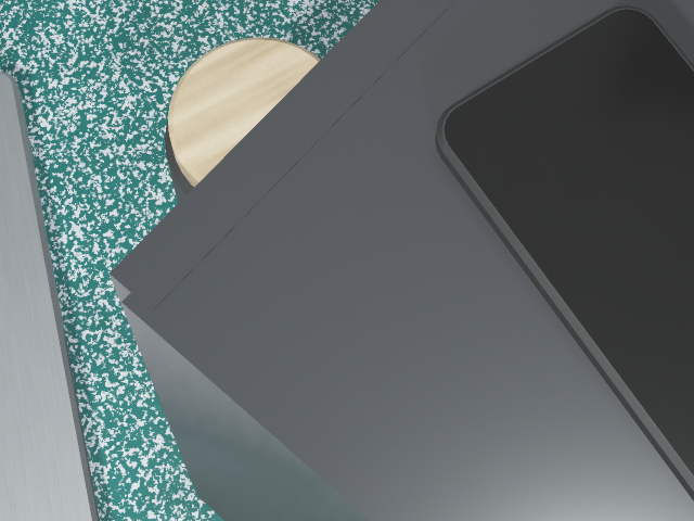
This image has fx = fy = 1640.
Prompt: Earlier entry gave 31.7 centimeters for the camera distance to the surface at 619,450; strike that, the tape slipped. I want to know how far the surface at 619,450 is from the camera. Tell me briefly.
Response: About 41.9 centimeters from the camera.

